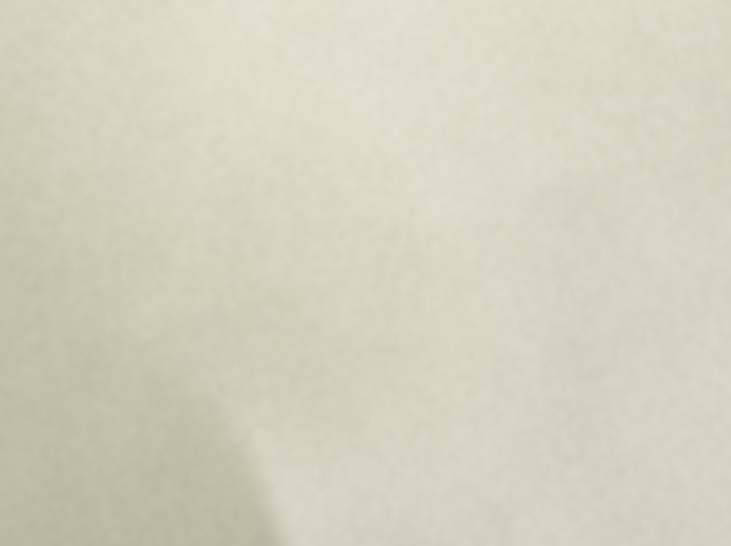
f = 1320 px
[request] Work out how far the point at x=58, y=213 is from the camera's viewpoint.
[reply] 0.116 m.
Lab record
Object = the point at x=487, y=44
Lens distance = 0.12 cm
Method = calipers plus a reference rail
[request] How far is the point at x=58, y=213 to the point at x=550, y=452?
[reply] 0.049 m.
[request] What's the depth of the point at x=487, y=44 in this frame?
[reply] 0.12 cm can't be right. It looks like about 0.124 m.
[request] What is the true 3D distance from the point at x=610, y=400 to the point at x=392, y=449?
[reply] 0.02 m.
